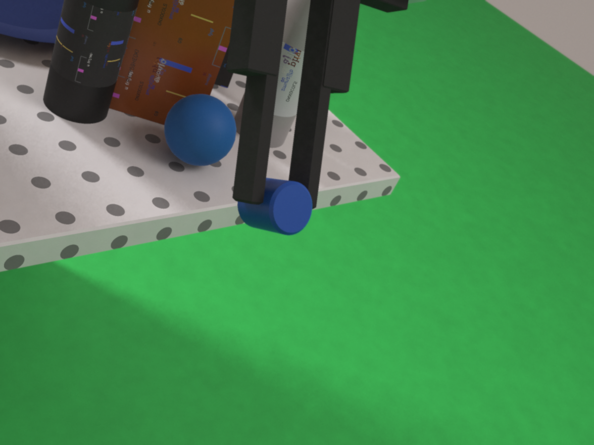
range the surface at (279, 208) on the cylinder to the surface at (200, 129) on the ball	12.8 inches.
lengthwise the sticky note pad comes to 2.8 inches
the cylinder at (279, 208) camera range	13.1 inches.
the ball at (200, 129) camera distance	25.2 inches.
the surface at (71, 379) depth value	55.1 inches.
